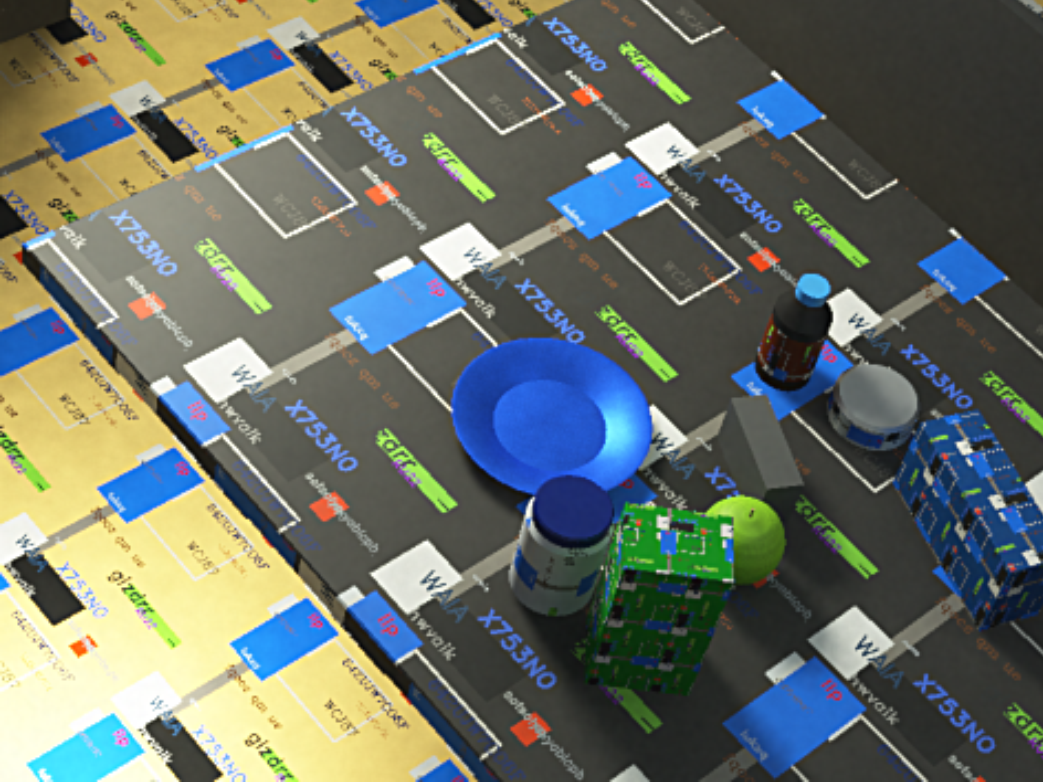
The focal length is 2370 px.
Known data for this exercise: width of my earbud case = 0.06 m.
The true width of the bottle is 0.05 m.
